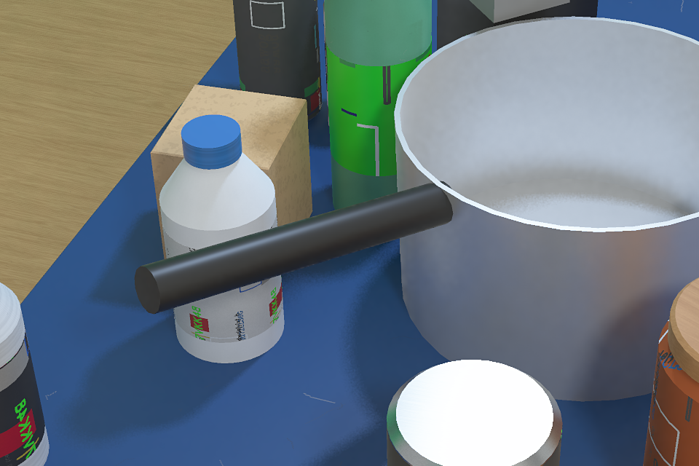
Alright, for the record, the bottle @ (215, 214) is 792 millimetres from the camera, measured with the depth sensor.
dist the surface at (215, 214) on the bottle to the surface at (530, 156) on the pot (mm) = 244
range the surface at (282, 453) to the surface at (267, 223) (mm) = 118
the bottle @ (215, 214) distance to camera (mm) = 792
